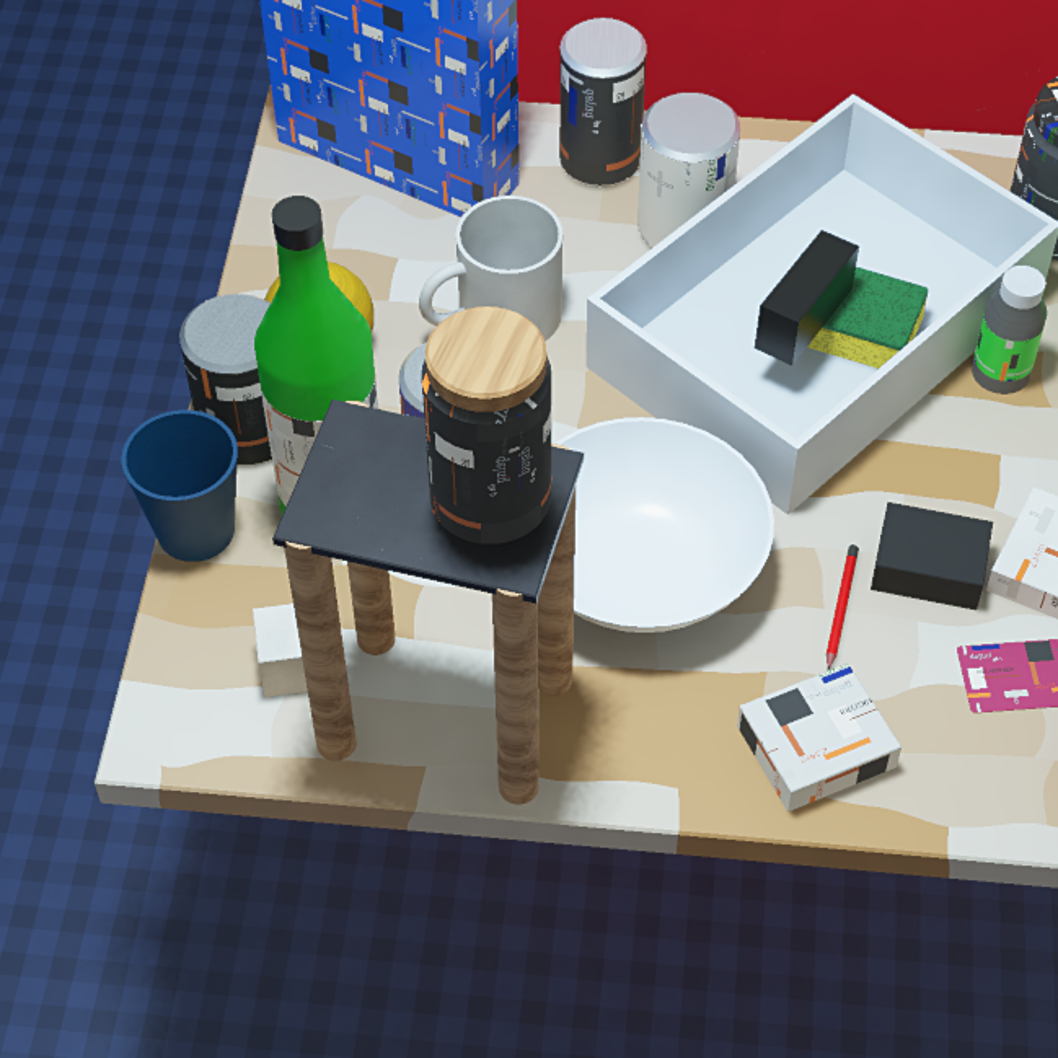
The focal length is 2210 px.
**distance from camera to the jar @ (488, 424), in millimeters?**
1173

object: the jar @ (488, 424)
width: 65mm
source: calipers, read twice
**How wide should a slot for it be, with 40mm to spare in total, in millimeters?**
105

